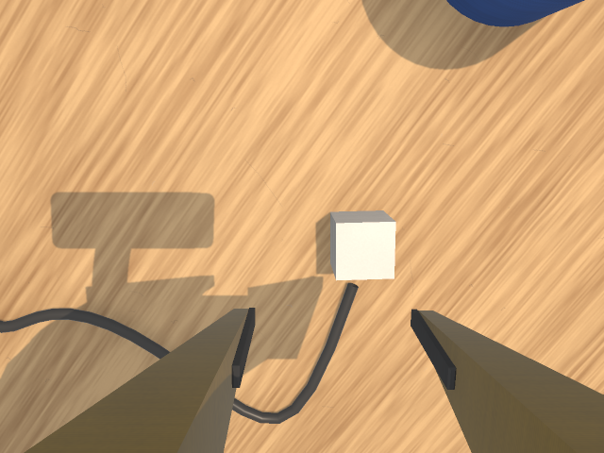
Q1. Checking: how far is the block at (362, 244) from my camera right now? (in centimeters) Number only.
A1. 19.8

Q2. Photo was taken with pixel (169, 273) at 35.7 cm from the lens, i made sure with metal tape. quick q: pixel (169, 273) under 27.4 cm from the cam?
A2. No.

